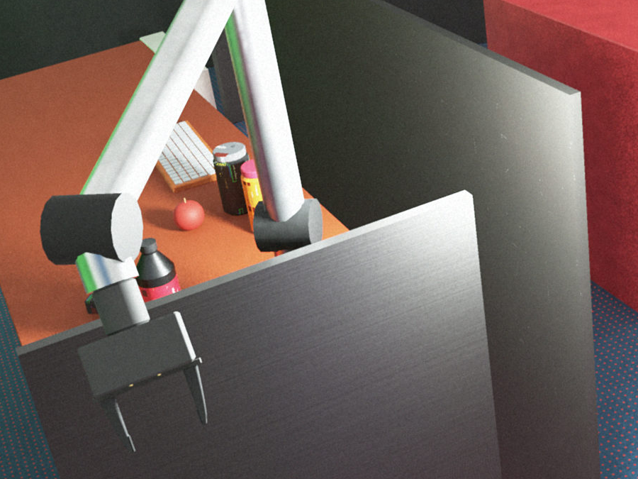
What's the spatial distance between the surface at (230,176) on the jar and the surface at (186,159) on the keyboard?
Approximately 34 cm.

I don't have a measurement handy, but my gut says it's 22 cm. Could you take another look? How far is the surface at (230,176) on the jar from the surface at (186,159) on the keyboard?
Approximately 34 cm.

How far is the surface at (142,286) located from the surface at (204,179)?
Approximately 60 cm.

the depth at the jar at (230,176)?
Approximately 218 cm.

